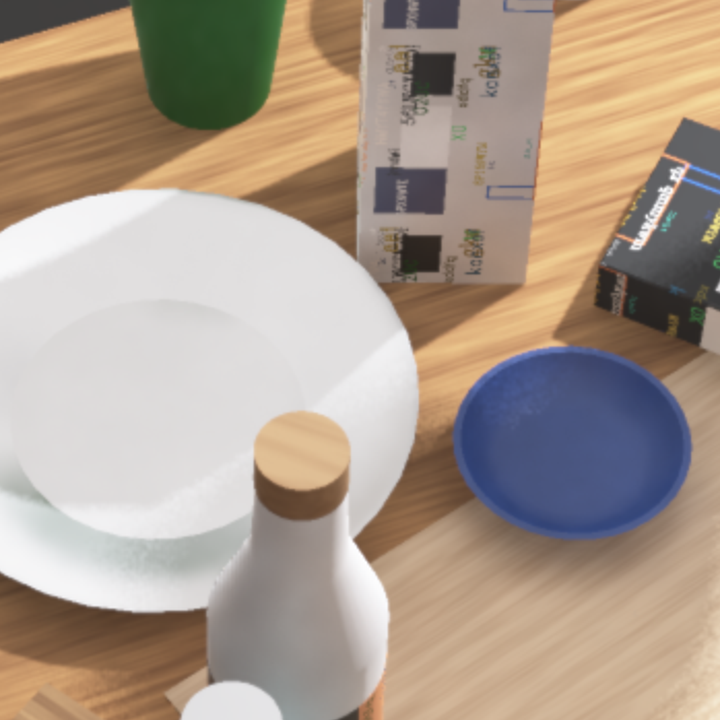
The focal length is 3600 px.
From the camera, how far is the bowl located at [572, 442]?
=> I'd say 4.6 ft.
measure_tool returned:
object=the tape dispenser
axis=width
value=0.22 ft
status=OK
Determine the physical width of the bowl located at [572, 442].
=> Maybe 0.3 ft.
